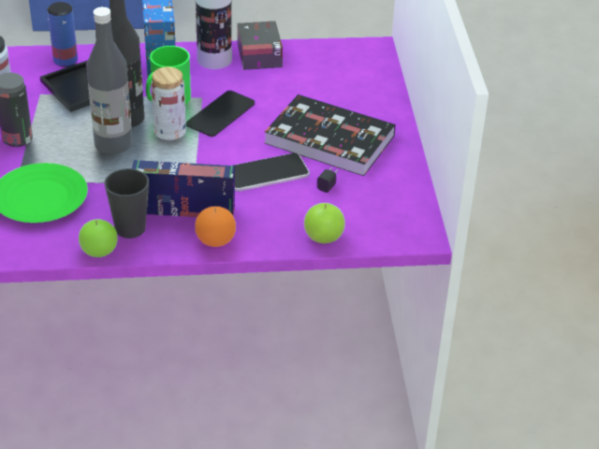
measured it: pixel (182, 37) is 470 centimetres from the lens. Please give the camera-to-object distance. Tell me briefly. That's 470 centimetres.
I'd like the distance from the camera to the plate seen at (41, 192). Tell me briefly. The depth is 284 centimetres.
